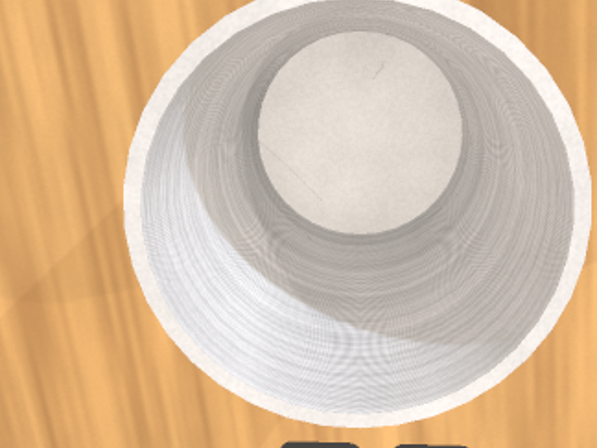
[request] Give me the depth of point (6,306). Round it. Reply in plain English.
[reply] 0.25 m.
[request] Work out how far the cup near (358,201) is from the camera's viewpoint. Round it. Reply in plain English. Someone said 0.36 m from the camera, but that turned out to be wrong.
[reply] It's roughly 0.23 m from the lens.
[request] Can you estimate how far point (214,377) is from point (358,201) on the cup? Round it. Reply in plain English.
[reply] 0.08 m or so.
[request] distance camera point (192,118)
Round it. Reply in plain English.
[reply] Looks like 0.17 m.
